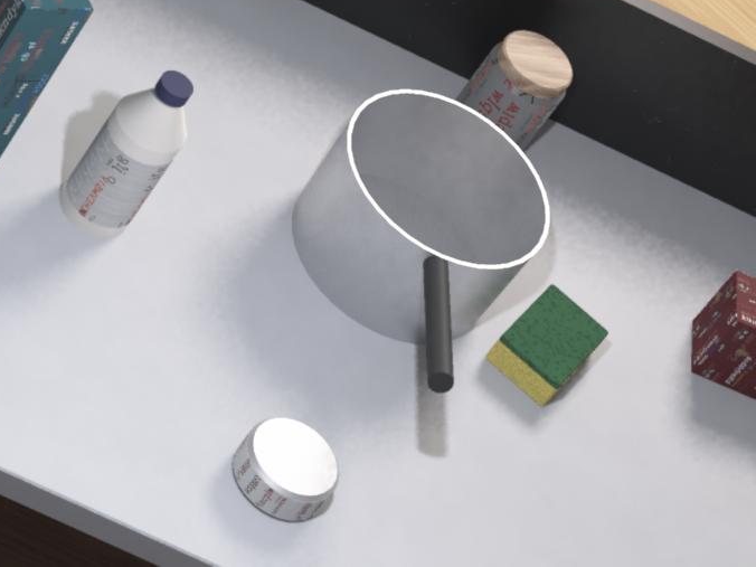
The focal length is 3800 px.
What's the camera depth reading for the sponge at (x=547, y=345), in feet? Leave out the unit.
11.1
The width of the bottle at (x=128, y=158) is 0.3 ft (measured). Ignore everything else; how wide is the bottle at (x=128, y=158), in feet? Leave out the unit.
0.3
